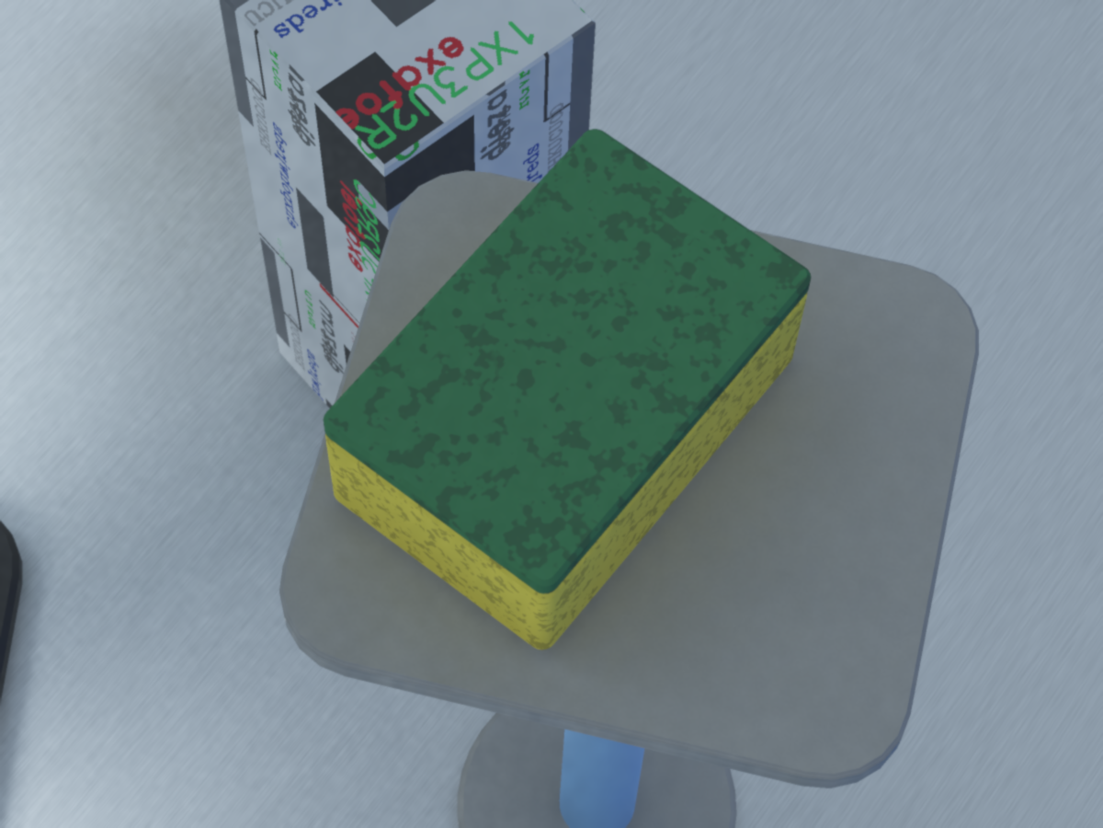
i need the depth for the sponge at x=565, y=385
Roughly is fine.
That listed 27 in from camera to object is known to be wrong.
20 in
